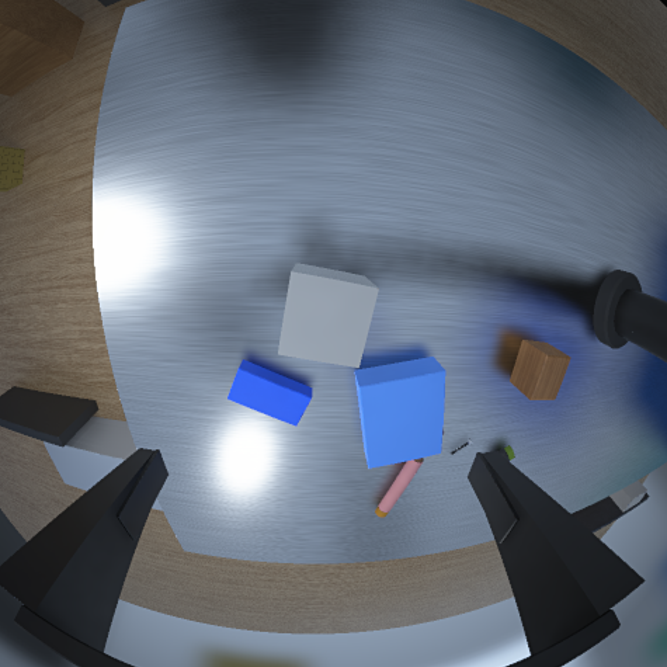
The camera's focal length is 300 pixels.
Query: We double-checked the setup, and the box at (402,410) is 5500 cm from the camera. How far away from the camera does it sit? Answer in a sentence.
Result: About 22.6 cm, going by the photo. Is 5500 cm a typo?
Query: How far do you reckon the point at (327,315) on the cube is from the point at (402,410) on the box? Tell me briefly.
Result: Looks like 10.5 cm.
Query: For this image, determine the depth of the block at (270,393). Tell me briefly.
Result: Approximately 22.7 cm.
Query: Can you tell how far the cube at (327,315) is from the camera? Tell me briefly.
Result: Maybe 17.4 cm.
